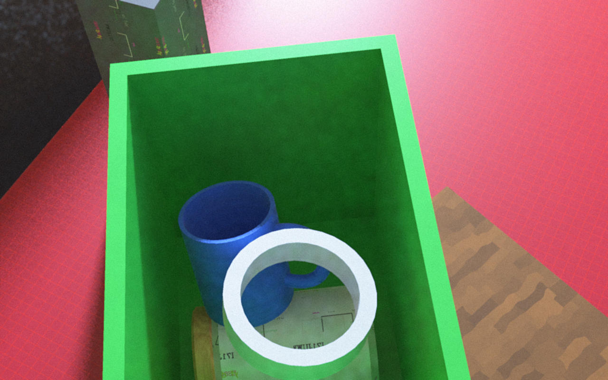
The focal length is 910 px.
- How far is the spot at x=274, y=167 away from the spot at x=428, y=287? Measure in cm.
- 23.8 cm.
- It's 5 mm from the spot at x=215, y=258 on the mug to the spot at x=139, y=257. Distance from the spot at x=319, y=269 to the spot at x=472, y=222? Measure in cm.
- 22.4 cm.
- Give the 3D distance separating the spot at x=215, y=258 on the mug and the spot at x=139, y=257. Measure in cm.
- That 5 mm doesn't fit this picture. I'd estimate 5 cm.
